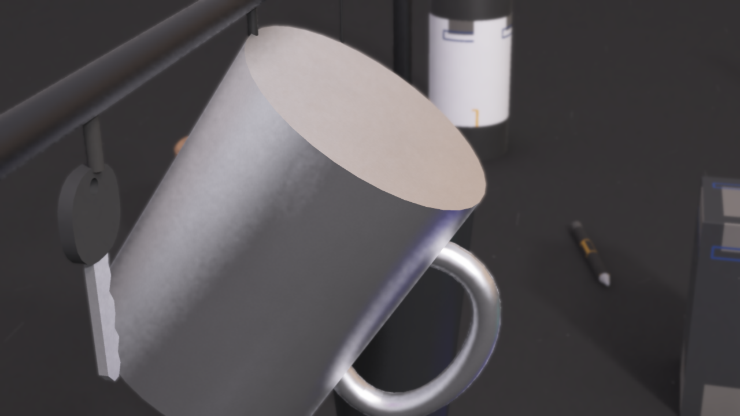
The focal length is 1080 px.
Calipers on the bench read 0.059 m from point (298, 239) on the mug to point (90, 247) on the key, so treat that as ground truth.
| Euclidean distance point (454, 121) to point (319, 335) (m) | 0.61 |
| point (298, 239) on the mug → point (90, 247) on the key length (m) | 0.059 |
